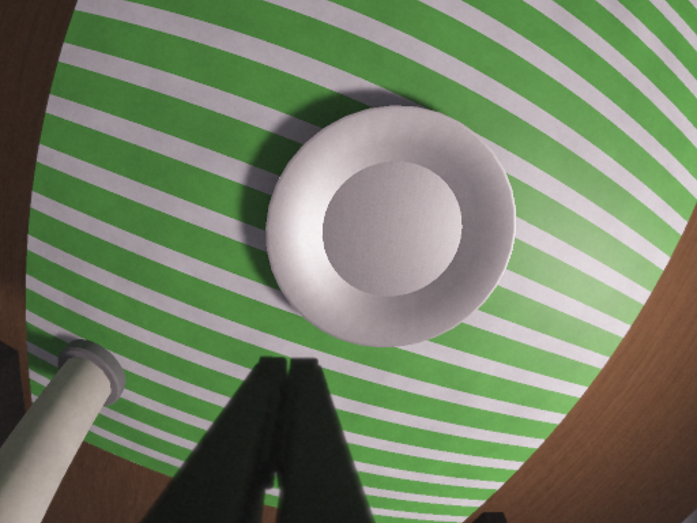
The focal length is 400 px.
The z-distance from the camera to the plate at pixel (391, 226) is 14 inches.
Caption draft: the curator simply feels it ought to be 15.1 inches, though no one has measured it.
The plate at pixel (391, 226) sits 14 inches from the camera.
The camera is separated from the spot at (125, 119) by 11.9 inches.
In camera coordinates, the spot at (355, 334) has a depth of 14.9 inches.
